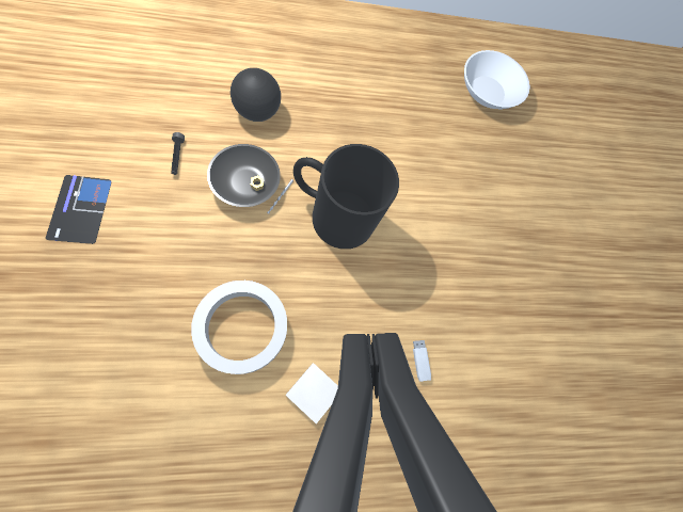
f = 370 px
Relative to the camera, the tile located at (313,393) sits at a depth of 42.3 cm.
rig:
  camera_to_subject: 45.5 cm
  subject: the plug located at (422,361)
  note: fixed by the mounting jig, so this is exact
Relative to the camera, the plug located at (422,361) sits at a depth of 45.5 cm.
